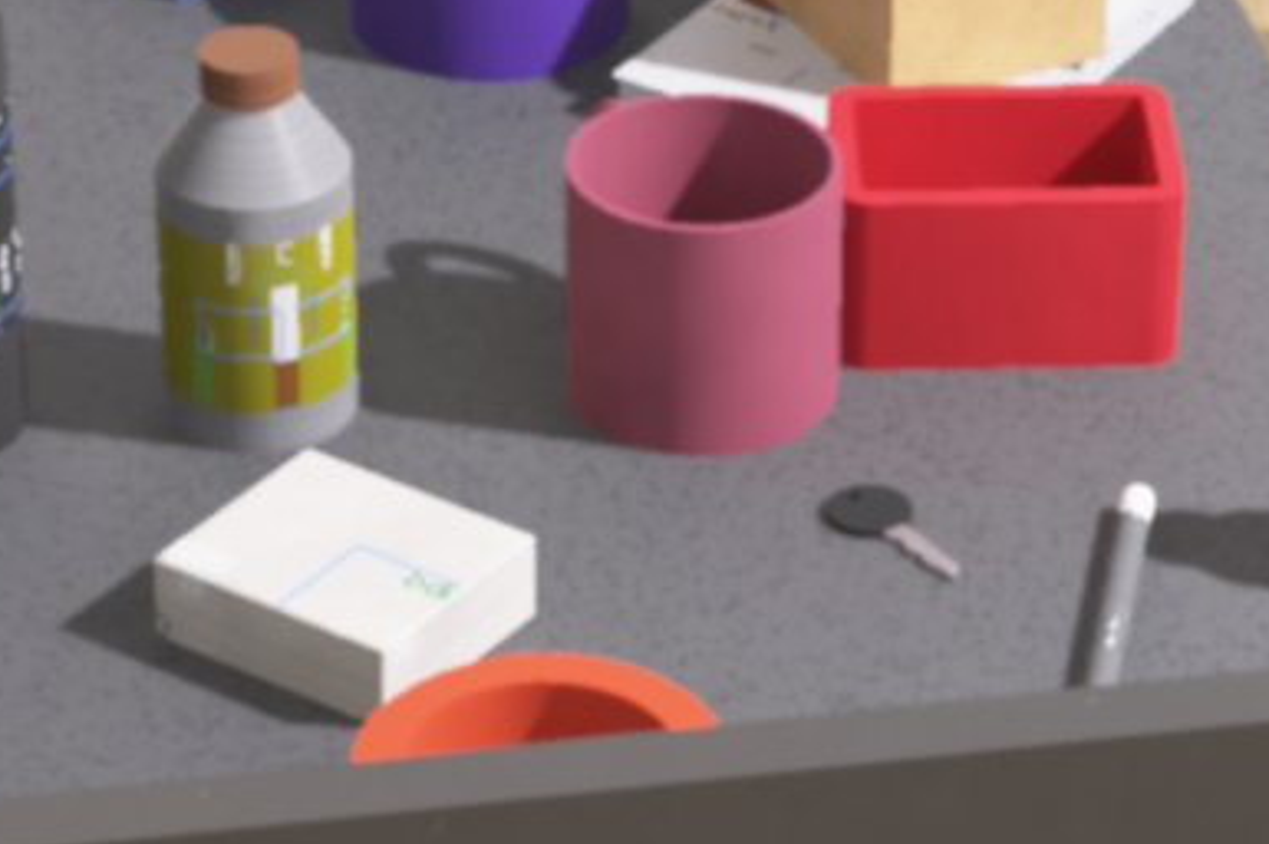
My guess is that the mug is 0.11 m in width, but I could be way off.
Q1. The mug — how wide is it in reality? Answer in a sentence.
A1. The mug measures 0.08 m across.

